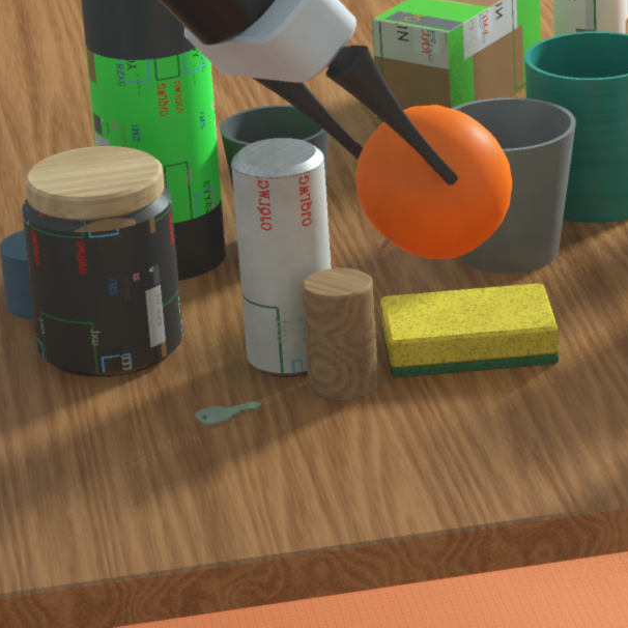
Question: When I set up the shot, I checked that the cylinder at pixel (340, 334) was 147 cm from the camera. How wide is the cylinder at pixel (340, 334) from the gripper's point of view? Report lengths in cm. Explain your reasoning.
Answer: Distance from the camera = 147.0 cm (given)
Edge pixels: (306, 336), (374, 332)
Apparent size = √((374 − 306)² + (336 − 332)²) = 68 px
Focal length ≈ 2960 px
Actual size = distance from the camera × apparent size / focal length = 147.0 × 68 / 2960 = 3.4 cm
